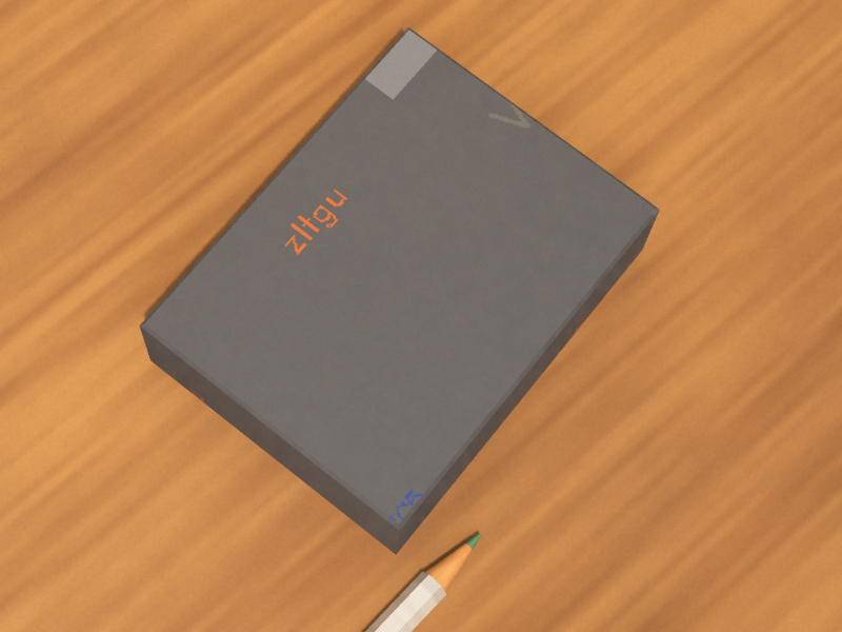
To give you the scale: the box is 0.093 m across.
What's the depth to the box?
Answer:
0.384 m
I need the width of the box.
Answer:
0.093 m
